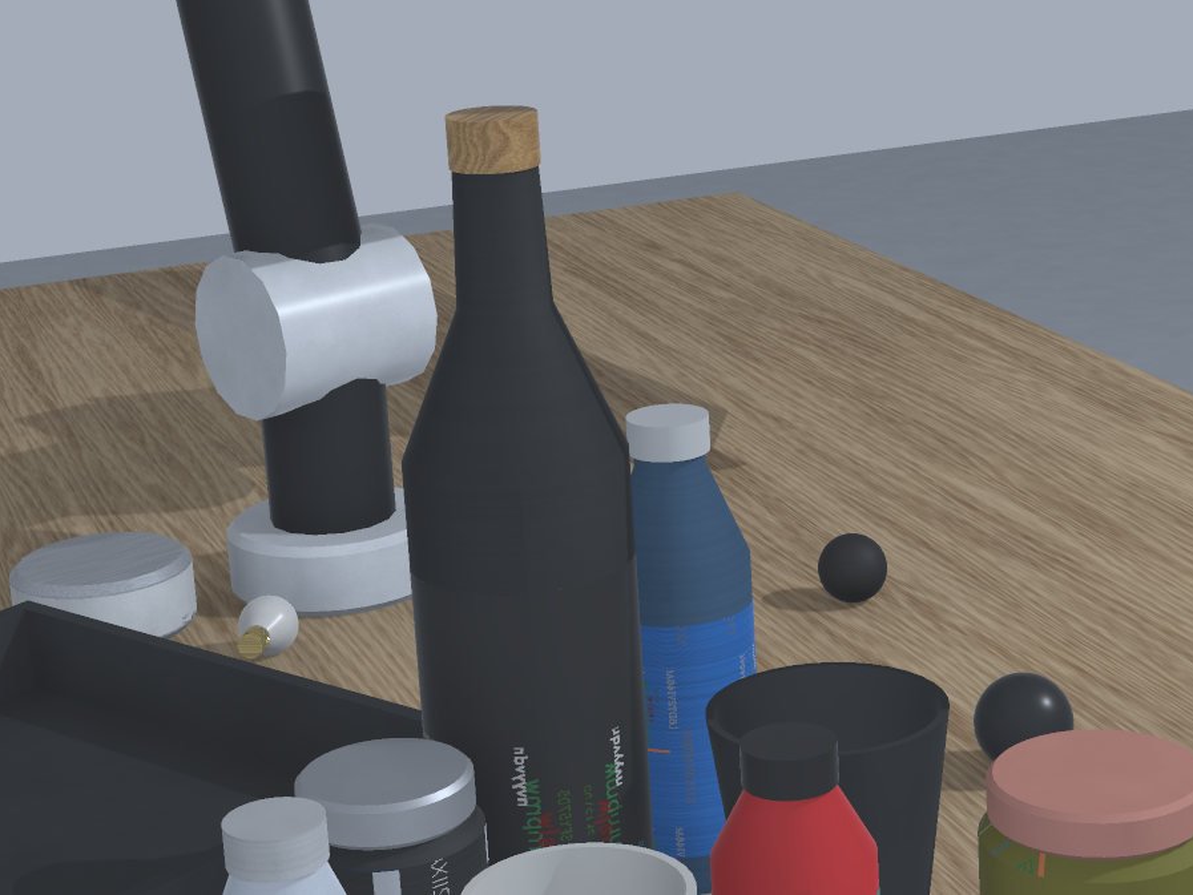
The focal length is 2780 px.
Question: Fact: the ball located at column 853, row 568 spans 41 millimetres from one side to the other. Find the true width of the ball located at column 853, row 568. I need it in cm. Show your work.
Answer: True size = 4.1 cm (as stated)
So the width is 4.1 cm.
